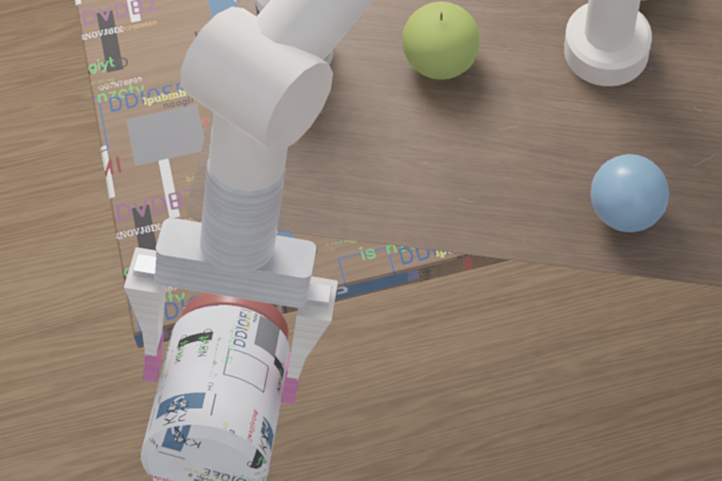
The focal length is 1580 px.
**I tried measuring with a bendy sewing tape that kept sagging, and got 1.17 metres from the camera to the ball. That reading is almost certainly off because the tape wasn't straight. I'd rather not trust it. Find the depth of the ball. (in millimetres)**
1330

